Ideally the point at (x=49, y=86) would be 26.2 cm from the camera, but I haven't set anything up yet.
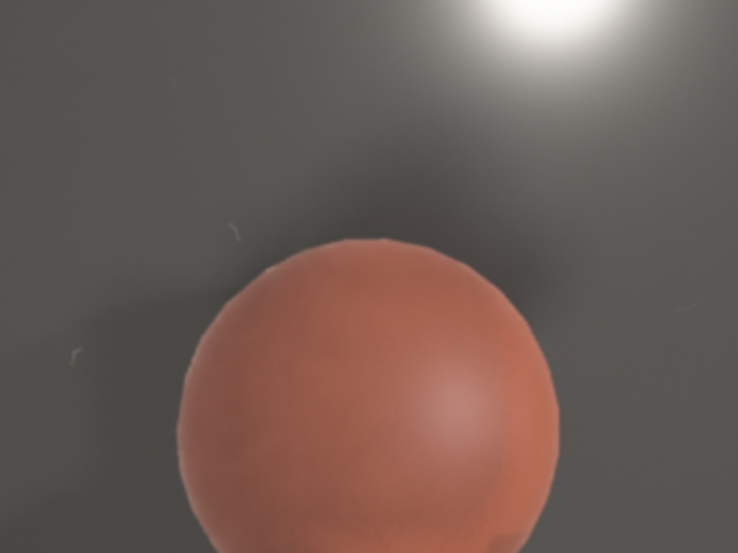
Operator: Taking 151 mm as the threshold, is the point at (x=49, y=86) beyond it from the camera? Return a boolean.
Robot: true
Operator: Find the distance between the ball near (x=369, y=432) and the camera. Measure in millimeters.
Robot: Depth: 127 mm.
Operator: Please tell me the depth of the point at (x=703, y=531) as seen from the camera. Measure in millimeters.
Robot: Close to 193 mm.
